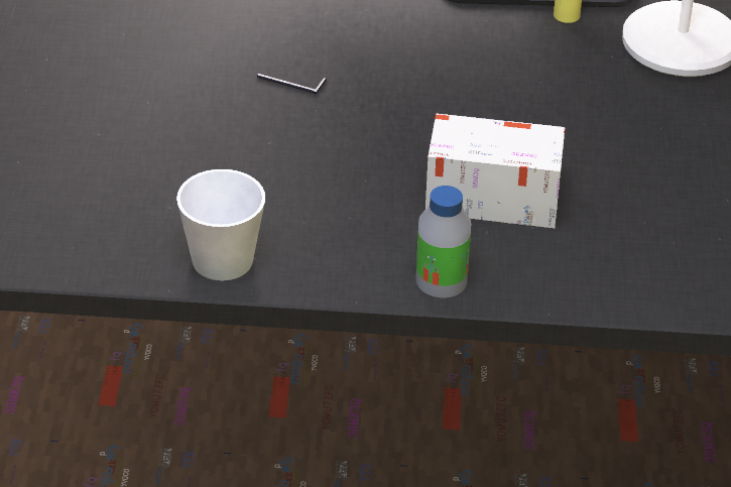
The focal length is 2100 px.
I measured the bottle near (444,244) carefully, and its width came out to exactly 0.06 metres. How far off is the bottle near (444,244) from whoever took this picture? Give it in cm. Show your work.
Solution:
True size ≈ 6.0 cm (from the question)
Edge pixels: (417, 240), (469, 242)
Size in the image = √((469 − 417)² + (242 − 240)²) = 52 px
Depth = focal length × true size ÷ size in the image = 2100 × 6.0 ÷ 52 = 242.3 cm
